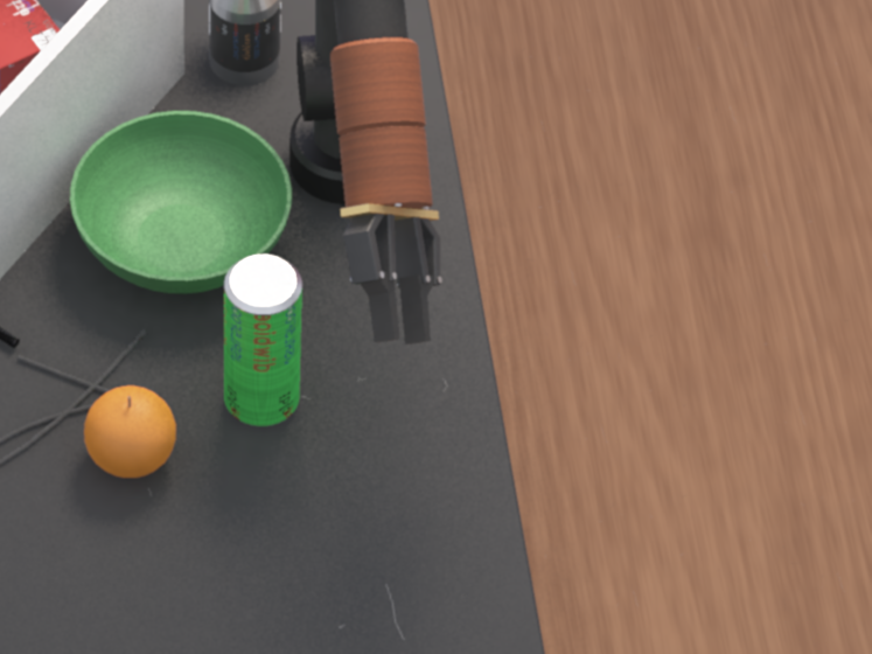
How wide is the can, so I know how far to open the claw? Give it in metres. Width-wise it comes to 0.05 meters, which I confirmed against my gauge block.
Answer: 0.05 meters
